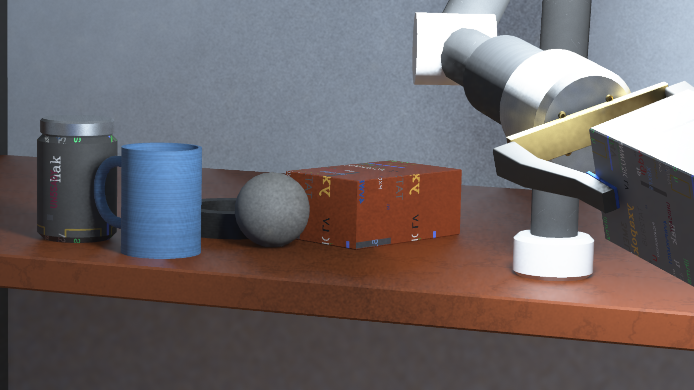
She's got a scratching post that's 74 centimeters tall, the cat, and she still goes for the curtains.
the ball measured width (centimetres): 7
